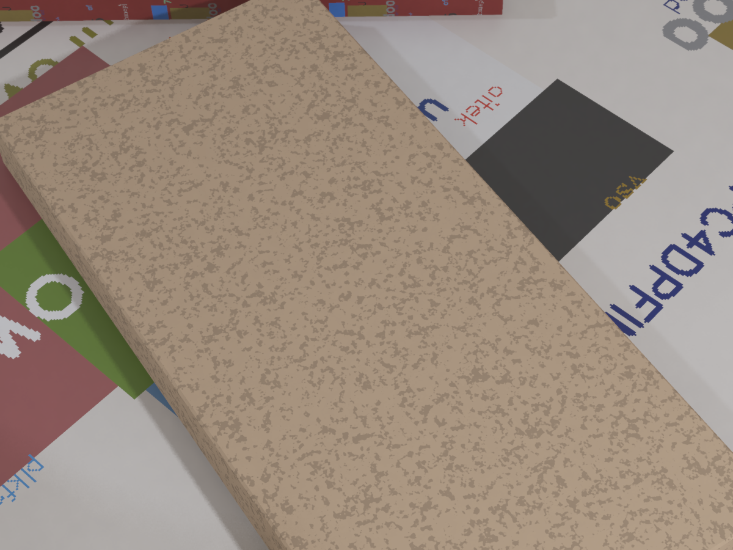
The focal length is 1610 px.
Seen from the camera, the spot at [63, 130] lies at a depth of 52.4 cm.
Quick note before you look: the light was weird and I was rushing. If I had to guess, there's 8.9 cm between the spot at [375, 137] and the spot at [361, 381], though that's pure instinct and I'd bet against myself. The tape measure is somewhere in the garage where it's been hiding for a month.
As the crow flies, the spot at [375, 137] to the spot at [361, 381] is 9.3 cm.
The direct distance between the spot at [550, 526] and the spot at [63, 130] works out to 20.7 cm.
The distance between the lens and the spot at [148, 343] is 47.4 cm.
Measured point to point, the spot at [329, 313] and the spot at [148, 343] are 5.4 cm apart.
